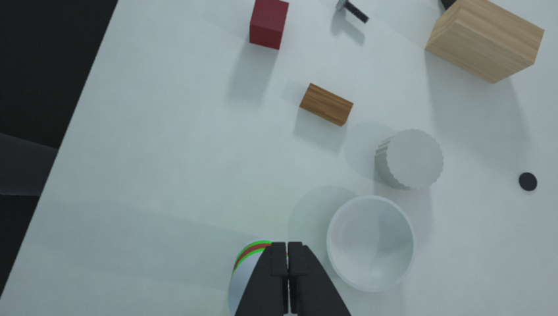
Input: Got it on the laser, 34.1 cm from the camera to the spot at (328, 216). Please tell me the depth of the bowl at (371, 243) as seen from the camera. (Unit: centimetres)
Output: 33.6 cm
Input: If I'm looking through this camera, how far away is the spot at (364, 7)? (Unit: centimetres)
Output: 39.2 cm
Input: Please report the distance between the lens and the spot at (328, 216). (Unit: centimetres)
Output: 34.1 cm
